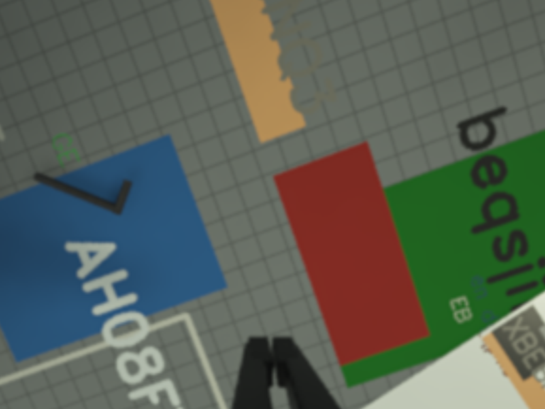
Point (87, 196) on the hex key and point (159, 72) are 6.5 cm apart.
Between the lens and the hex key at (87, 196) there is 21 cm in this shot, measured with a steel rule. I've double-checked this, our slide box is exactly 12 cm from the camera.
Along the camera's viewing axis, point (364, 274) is 22.2 cm out.
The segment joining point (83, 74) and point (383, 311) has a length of 17.5 cm.
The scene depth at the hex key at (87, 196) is 21 cm.
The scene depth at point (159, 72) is 21.3 cm.
